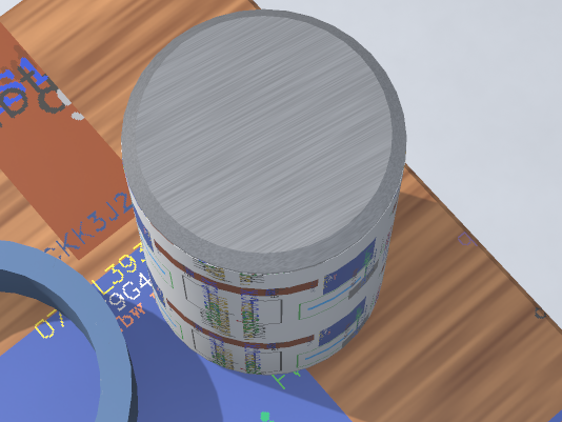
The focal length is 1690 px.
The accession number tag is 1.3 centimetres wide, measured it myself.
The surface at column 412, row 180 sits 54.7 centimetres from the camera.
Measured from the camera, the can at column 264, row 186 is 42.9 centimetres away.
